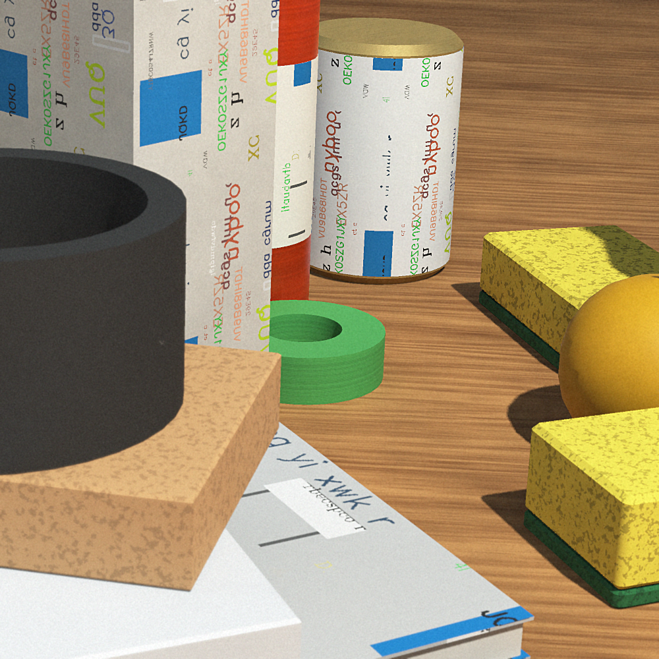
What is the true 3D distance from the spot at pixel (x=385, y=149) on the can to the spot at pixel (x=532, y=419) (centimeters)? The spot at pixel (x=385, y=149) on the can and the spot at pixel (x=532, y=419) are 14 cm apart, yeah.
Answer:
14 cm.
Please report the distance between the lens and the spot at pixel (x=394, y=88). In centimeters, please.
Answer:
63.2 cm.
